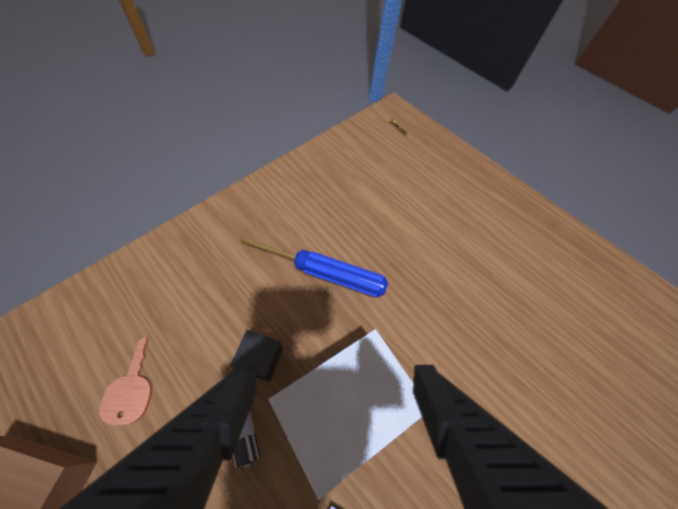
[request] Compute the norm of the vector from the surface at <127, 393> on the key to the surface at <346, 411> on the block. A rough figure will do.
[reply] It comes to 6 in.
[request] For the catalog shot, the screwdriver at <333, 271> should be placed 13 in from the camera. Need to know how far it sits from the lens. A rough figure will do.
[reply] Close to 9 in.
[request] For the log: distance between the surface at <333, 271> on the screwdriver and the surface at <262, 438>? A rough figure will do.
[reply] About 5 in.
